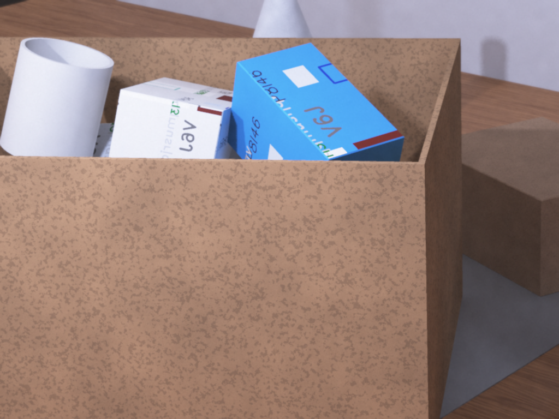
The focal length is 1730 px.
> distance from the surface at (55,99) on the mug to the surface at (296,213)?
Taking depth into account, the surface at (55,99) on the mug and the surface at (296,213) are 0.26 metres apart.
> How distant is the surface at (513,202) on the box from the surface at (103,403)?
Measured in 3D, the distance from the surface at (513,202) on the box to the surface at (103,403) is 0.422 metres.
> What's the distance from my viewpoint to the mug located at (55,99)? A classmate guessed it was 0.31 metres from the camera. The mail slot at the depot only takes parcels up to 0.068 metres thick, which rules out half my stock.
The mug located at (55,99) has a depth from the camera of 1.284 metres.
